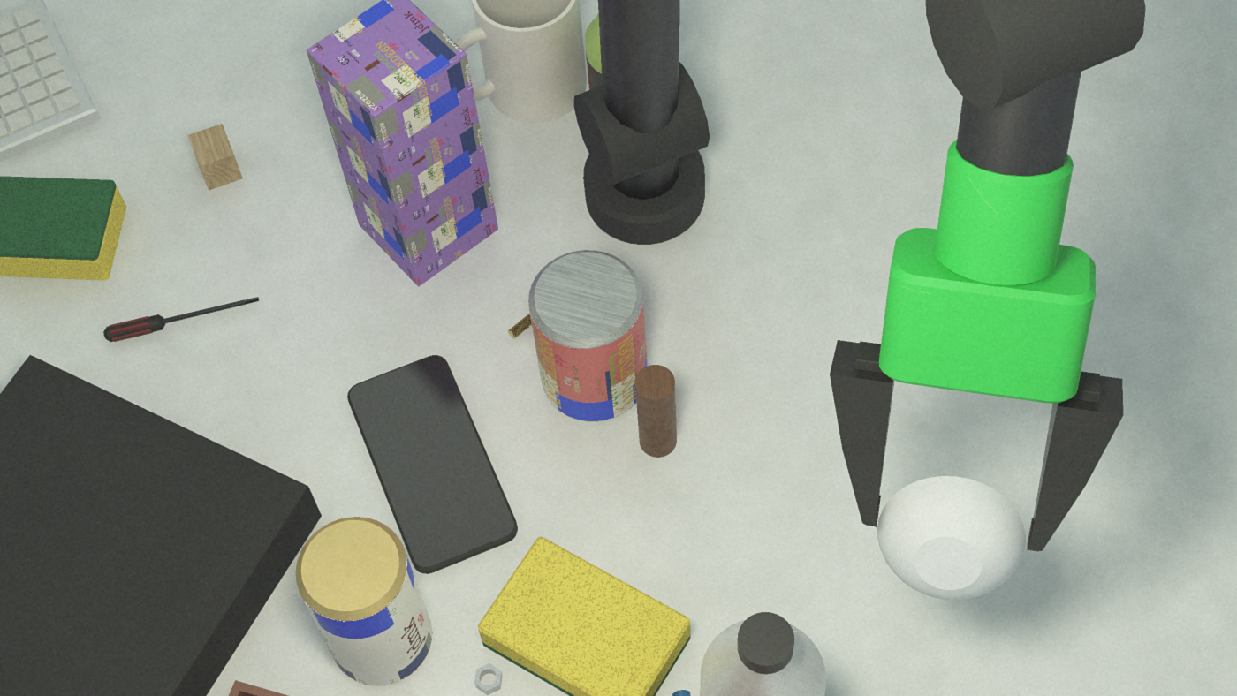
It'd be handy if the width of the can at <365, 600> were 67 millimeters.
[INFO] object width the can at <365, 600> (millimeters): 63
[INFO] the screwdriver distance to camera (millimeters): 1287
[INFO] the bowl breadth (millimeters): 78
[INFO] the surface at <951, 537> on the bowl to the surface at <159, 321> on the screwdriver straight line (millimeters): 611
